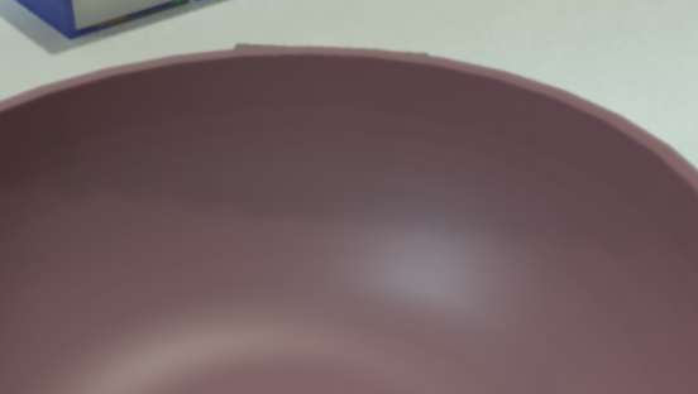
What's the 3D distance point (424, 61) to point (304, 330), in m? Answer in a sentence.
The distance from point (424, 61) to point (304, 330) is 0.048 m.

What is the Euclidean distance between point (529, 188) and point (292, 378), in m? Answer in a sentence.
The straight-line distance between point (529, 188) and point (292, 378) is 0.047 m.

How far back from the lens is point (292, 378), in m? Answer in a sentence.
Seen from the camera, point (292, 378) lies at a depth of 0.233 m.

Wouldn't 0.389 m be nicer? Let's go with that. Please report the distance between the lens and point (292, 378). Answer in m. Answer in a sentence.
The distance from the camera to point (292, 378) is 0.233 m.

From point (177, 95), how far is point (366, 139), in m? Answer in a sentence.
The segment joining point (177, 95) and point (366, 139) has a length of 0.032 m.

